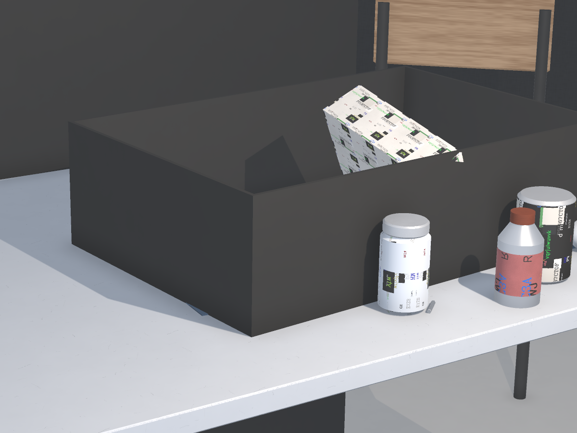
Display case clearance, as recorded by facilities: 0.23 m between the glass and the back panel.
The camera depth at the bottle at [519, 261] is 1.81 m.
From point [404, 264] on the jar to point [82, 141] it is 0.47 m.
